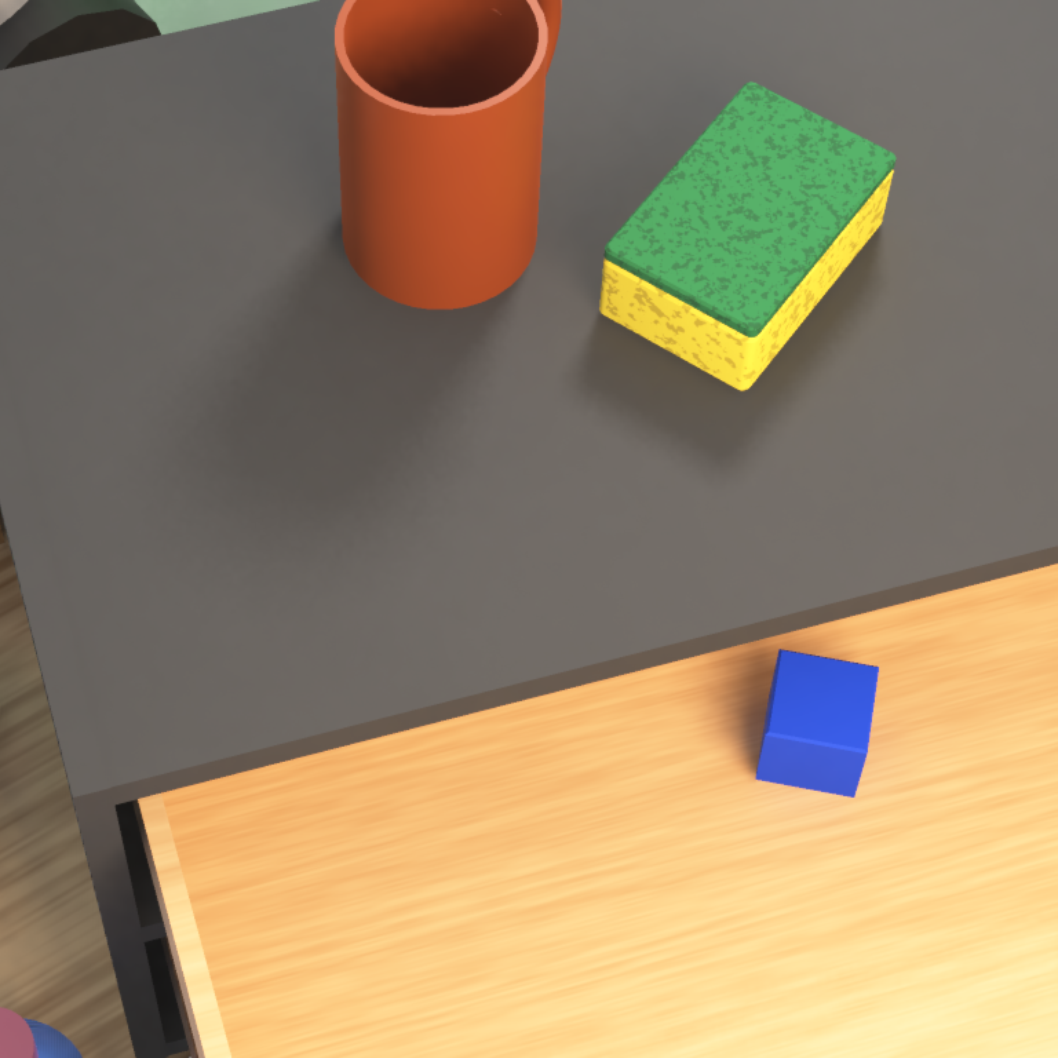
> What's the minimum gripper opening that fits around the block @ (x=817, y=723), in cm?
approx. 4 centimetres
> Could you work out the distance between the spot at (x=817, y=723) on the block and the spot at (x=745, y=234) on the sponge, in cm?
approx. 17 centimetres
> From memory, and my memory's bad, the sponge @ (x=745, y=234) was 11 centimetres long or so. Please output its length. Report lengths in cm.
approx. 10 centimetres
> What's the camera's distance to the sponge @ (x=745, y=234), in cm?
approx. 94 centimetres
